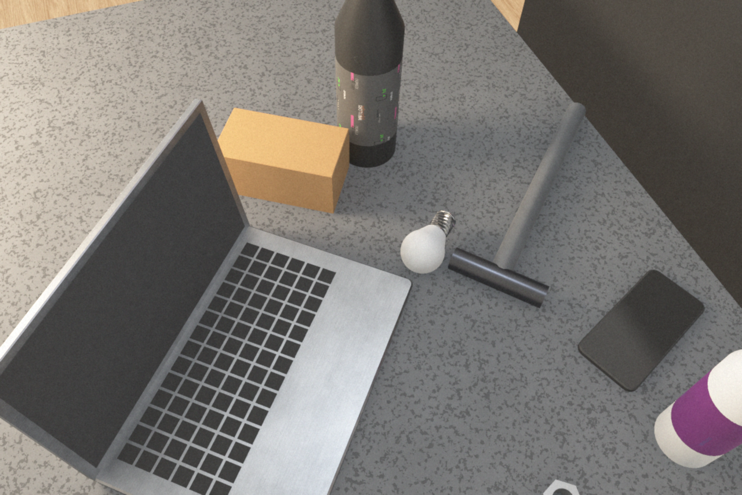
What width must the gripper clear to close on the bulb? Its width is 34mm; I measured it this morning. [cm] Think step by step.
Physical size ≈ 3.4 cm (from the question)
So the width is 3.4 cm.
